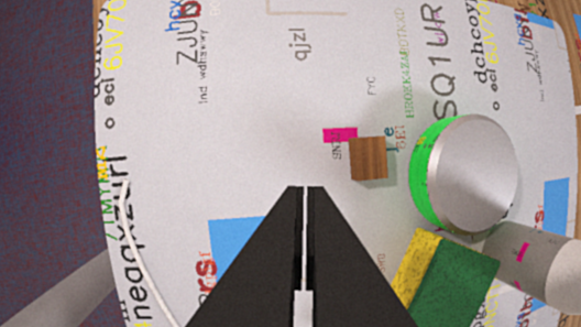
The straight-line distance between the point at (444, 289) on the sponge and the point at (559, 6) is 13.3in.
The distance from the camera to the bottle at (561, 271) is 5.3in.
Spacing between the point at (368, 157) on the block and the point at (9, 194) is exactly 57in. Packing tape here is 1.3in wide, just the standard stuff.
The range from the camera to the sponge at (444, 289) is 7.2in.
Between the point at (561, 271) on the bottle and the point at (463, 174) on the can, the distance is 3.6in.
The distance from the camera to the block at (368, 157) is 7.9in.
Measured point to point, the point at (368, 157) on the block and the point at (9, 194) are 57in apart.
